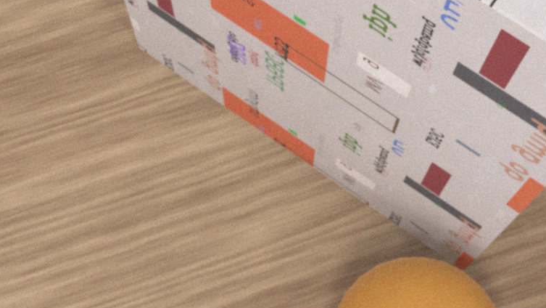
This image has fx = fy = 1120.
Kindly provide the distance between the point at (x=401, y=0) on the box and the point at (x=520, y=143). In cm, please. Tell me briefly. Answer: I'd say 7.2 cm.
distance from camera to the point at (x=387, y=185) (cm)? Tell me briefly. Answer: The depth is 52.3 cm.
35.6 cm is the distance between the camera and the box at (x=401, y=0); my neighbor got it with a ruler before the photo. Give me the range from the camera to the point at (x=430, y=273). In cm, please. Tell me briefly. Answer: That's 52.7 cm.
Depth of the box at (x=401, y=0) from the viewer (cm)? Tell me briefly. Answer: Depth: 35.6 cm.
